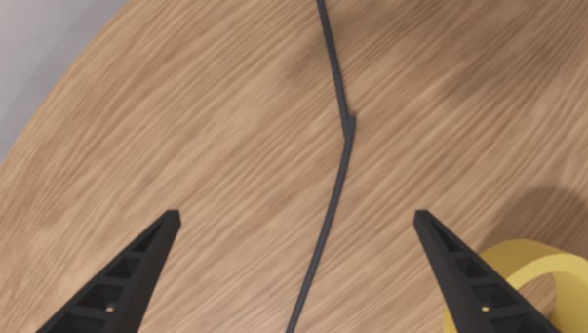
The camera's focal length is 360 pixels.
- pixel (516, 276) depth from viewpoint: 6 inches
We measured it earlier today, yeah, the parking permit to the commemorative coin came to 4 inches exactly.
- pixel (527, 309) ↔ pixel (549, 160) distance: 6 inches
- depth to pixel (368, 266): 8 inches
